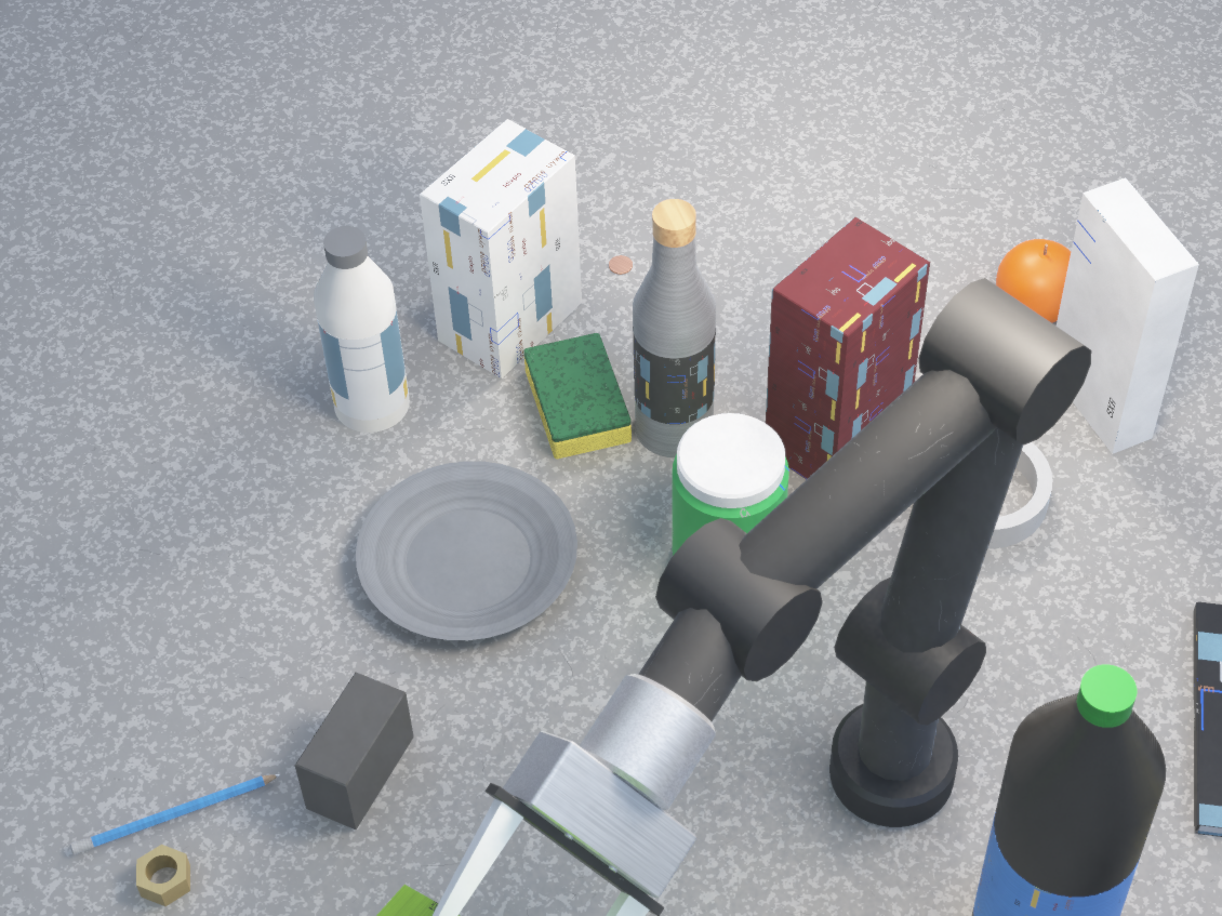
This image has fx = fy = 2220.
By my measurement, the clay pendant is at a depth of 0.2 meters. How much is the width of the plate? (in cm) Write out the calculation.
Depth ≈ 160.8 cm
Edge pixels: (356, 550), (576, 550)
Size in pixels = 576 - 356 = 220 px
Actual size = depth · size in pixels / focal length = 160.8 · 220 / 2220 = 15.9 cm
